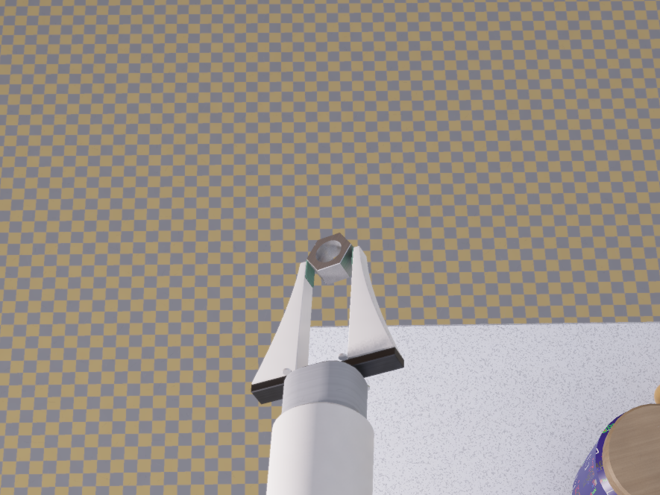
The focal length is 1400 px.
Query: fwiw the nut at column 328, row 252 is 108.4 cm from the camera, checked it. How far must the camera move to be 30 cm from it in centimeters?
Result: 78.4
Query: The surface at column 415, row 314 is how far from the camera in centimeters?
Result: 248.9
